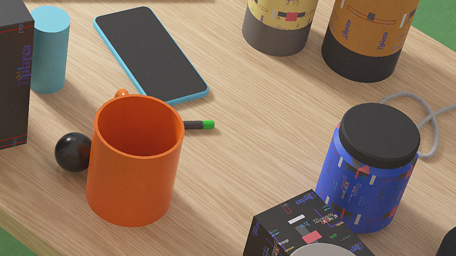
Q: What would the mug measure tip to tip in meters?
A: approximately 0.127 m
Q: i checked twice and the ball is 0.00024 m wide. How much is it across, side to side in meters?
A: 0.00024 m can't be right. It looks like about 0.035 m.
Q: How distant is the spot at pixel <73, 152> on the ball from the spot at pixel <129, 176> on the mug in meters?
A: approximately 0.086 m
